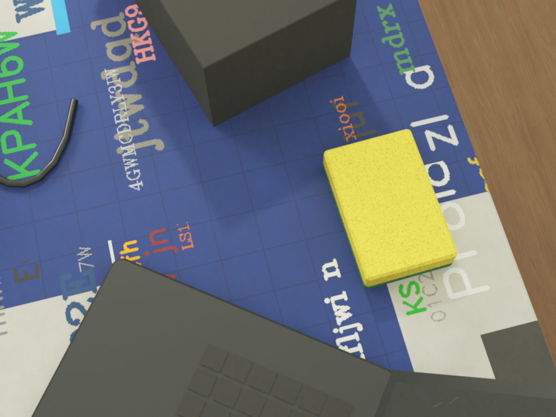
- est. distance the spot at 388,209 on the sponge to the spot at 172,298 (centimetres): 17.2
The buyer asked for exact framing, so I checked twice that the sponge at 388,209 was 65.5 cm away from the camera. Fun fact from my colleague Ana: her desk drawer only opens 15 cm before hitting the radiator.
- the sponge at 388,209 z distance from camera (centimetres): 65.5
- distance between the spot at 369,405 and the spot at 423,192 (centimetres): 16.2
